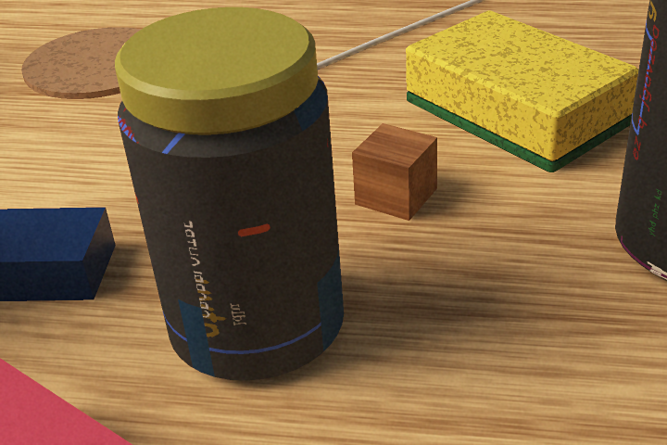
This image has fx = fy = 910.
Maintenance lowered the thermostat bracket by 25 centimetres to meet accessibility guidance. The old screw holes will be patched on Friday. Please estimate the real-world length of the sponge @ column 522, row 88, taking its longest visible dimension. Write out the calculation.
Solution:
Depth ~ 47.3 cm
Endpoints: (407, 48), (621, 130)
Apparent size = sqrt((621 - 407)**2 + (130 - 48)**2) = 229 px
True size = depth * apparent size / focal length = 47.3 * 229 / 910 = 11.9 cm
